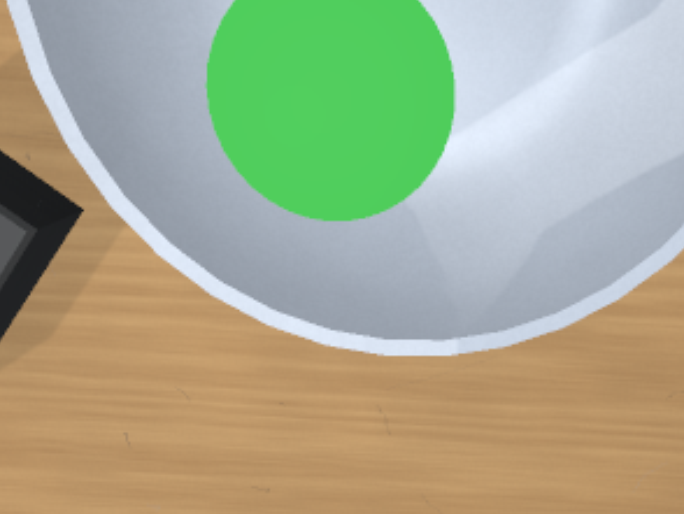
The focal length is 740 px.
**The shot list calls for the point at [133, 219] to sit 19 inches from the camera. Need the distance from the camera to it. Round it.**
5 inches

